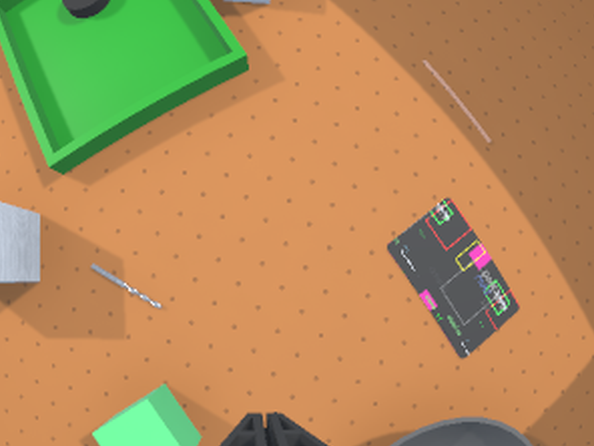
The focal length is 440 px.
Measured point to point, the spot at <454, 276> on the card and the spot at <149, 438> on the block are 200mm apart.
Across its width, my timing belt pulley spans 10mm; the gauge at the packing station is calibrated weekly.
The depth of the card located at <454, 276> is 257mm.
